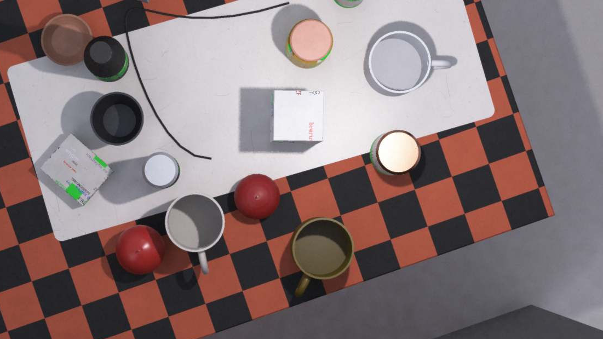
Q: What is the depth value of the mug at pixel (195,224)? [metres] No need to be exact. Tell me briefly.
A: Roughly 3 m.
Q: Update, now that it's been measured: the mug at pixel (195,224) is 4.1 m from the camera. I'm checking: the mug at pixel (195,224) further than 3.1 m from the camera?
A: Yes
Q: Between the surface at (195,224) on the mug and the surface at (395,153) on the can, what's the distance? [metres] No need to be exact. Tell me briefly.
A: It comes to 0.5 m.
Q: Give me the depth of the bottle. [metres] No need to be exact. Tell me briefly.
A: That's 3.8 m.
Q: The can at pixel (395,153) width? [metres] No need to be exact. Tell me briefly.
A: 0.1 m wide.
